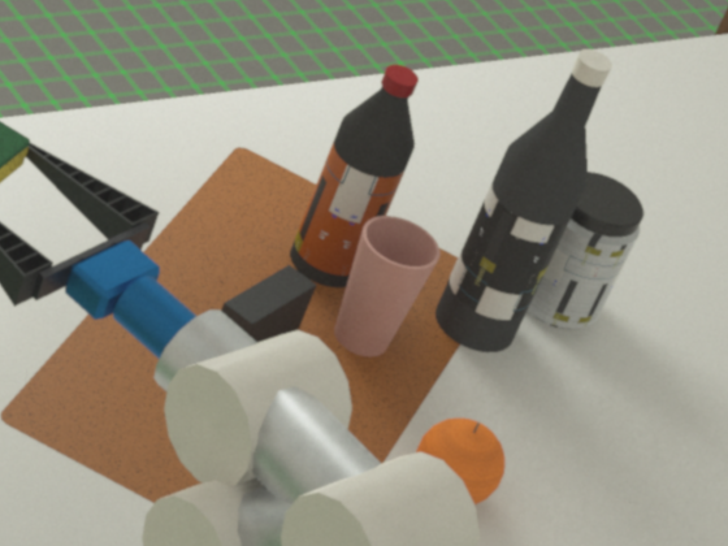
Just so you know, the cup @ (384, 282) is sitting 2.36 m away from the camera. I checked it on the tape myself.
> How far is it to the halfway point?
That comes to 1.18 m.
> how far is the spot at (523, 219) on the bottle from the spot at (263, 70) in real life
It comes to 1.79 m.
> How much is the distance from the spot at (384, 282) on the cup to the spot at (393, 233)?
I get 0.06 m.
